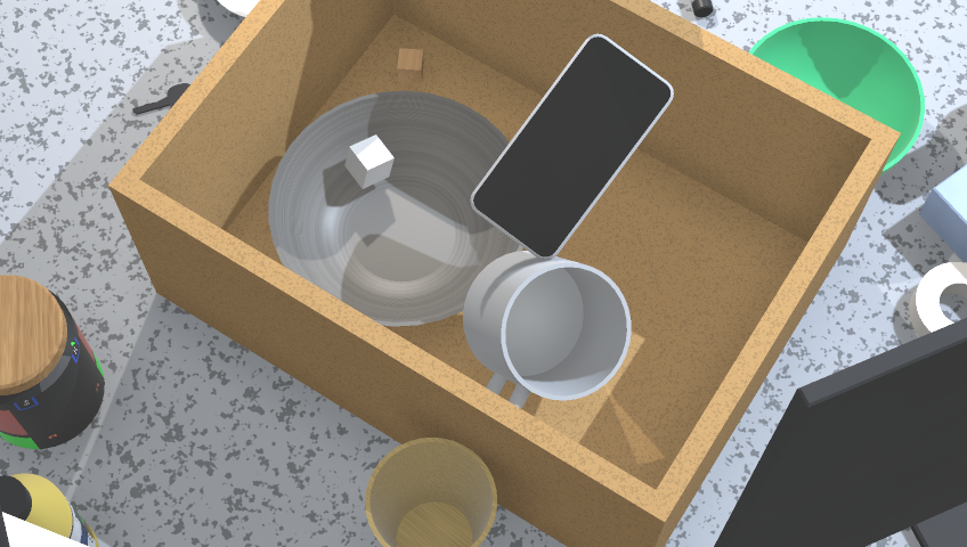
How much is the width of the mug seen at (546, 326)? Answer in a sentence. It's about 11.2 centimeters across.
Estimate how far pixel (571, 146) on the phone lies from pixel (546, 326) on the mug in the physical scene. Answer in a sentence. It comes to 14 centimeters.
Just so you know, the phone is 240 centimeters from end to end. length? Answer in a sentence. That 240 centimeters doesn't fit this picture. I'd estimate 14 centimeters.
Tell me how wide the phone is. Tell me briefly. 6.8 centimeters wide.
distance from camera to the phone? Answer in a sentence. It's 105.5 centimeters away.
